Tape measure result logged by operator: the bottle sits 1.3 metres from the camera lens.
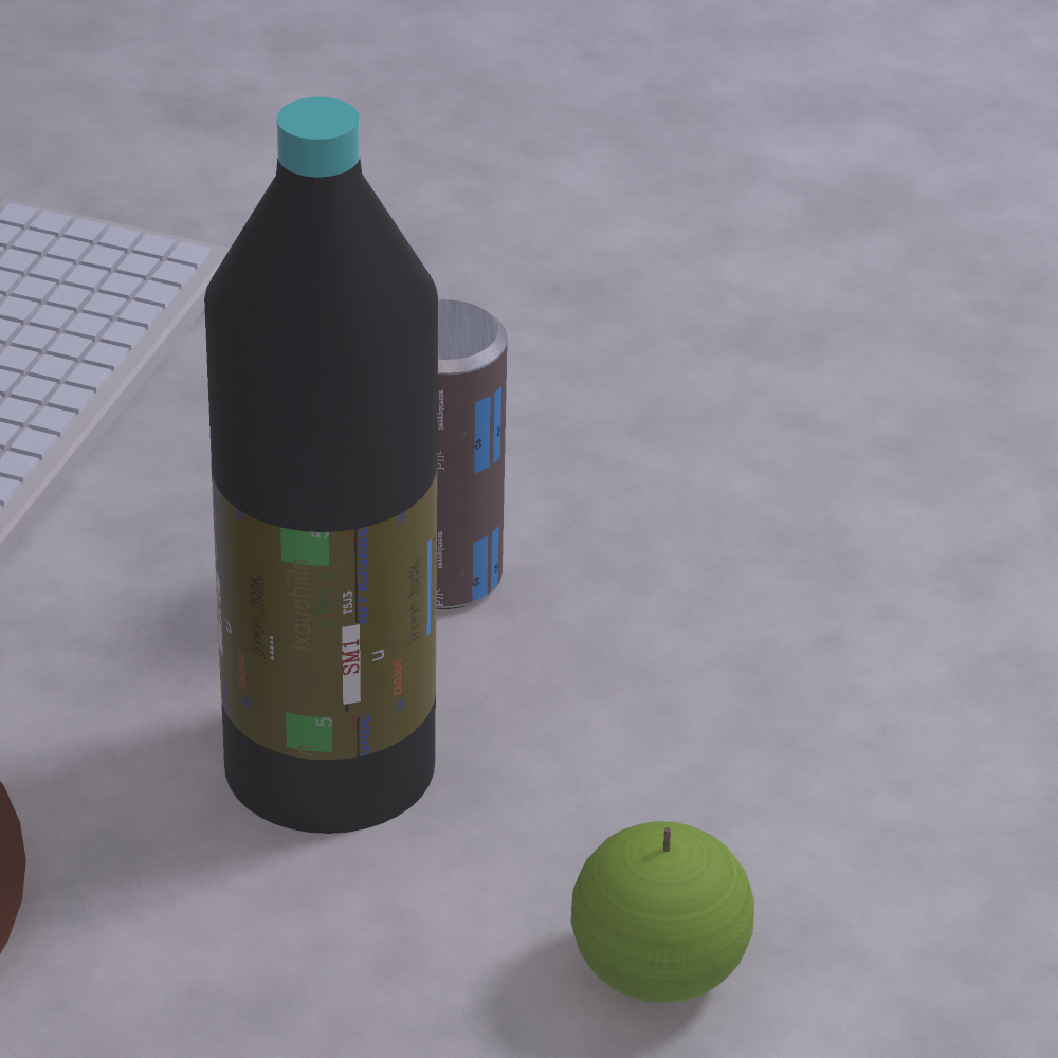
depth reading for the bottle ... 1.3 metres
